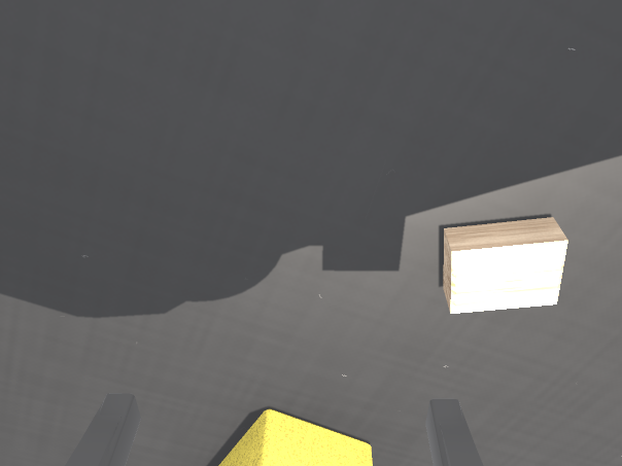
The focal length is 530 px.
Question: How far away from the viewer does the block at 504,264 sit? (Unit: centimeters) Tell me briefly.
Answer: About 18.4 centimeters.

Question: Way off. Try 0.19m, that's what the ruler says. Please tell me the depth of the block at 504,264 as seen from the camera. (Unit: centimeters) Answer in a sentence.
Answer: No need to estimate: it's 19 centimeters.

